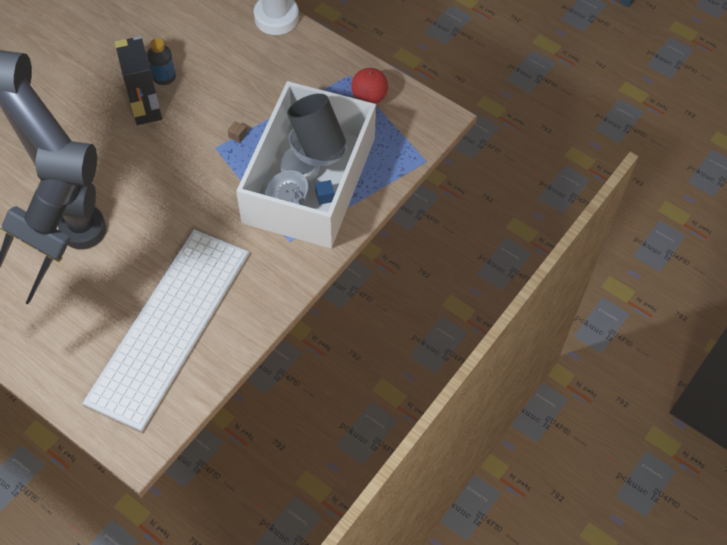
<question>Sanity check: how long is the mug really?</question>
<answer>0.14m</answer>
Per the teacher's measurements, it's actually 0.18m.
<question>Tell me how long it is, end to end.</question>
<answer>0.18m</answer>
